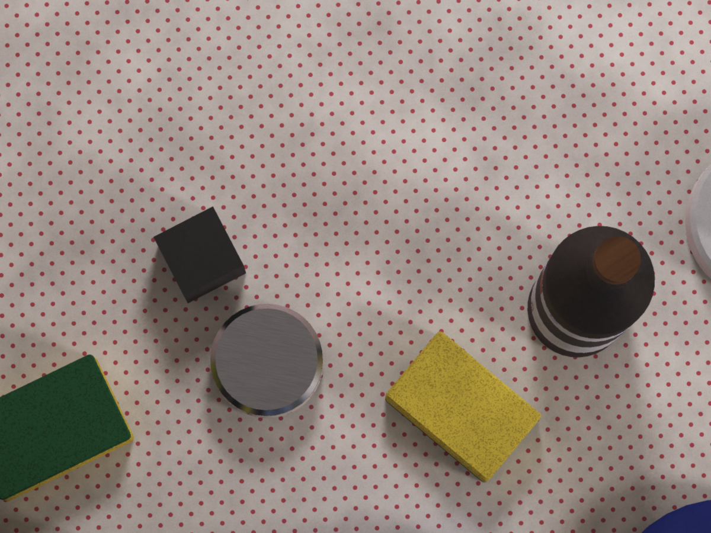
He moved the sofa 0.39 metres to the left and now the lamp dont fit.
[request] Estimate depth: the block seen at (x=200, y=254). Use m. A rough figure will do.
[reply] about 1.9 metres
